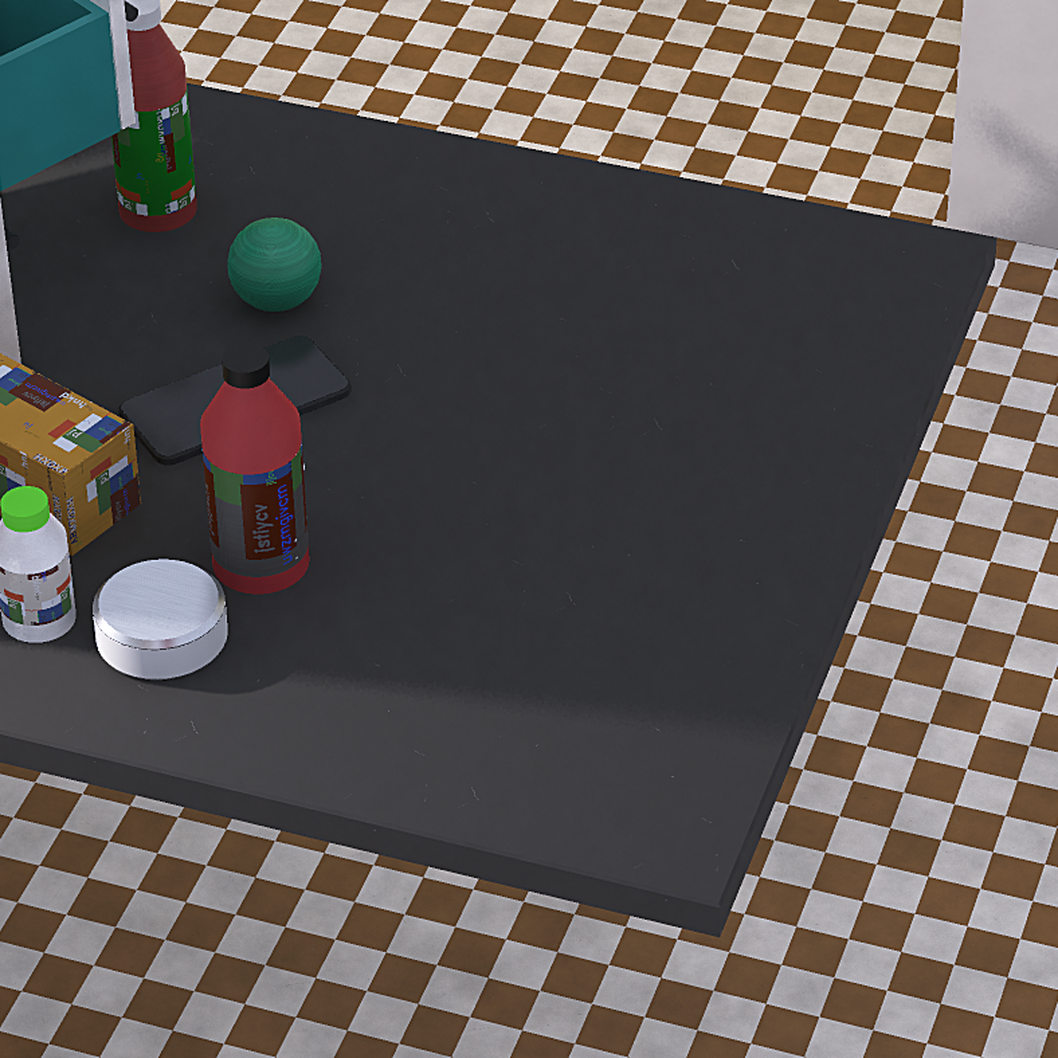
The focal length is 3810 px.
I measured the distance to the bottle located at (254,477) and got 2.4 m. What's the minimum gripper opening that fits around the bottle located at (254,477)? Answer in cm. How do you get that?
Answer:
Distance from the camera ≈ 240.0 cm, as given
Edges: (205, 471), (302, 464)
Span in the image = √((302 − 205)² + (471 − 464)²) = 97 px
Actual span = distance from the camera × span in the image ÷ focal length = 240.0 × 97 ÷ 3810 = 6.1 cm
